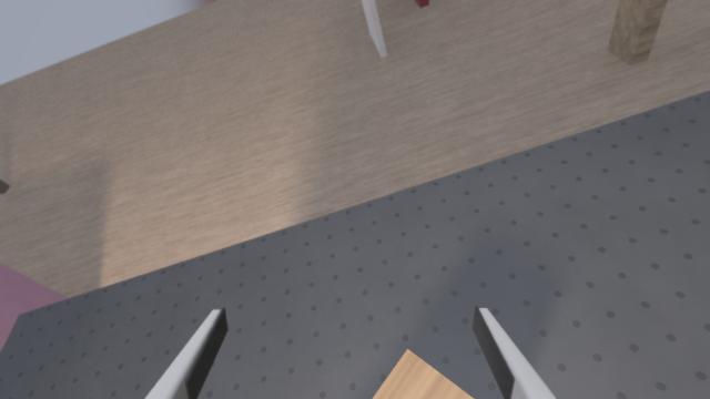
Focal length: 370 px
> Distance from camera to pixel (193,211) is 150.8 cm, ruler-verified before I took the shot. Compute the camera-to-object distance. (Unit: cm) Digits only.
150.8
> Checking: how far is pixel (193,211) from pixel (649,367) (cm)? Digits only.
157
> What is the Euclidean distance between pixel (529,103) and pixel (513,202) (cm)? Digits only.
133.8
